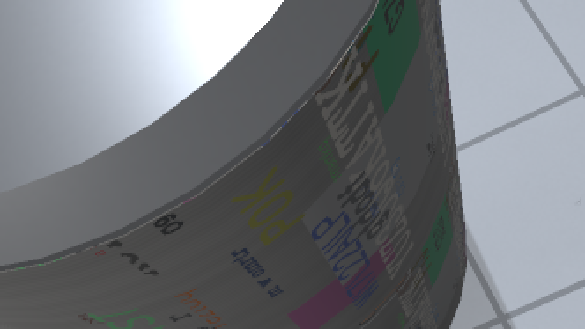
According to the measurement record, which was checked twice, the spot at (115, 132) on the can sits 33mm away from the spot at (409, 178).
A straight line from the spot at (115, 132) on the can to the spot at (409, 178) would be 33mm long.
